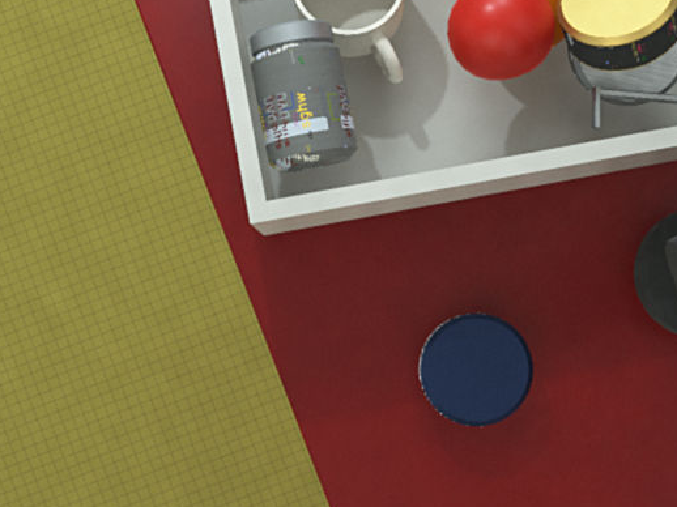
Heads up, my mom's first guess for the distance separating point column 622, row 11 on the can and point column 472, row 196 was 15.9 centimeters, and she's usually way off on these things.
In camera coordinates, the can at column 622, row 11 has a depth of 91.6 centimeters.
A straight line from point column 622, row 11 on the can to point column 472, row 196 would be 19.9 centimeters long.
